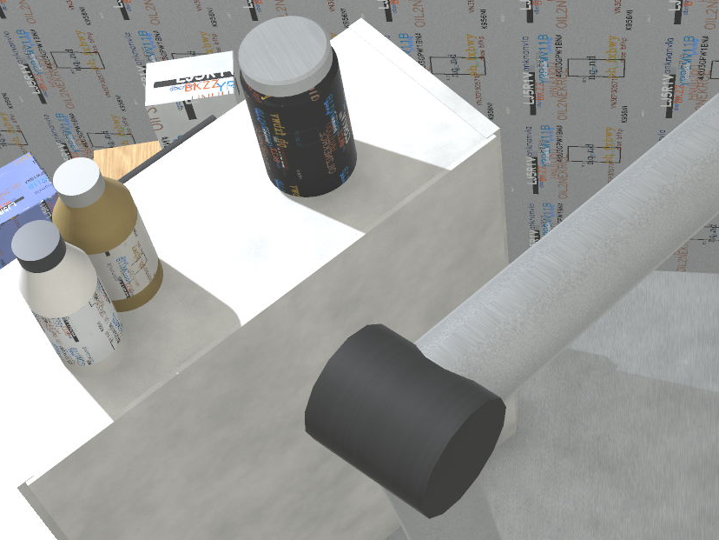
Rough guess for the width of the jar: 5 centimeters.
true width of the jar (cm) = 6
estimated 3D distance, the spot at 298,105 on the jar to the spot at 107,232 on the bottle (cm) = 15
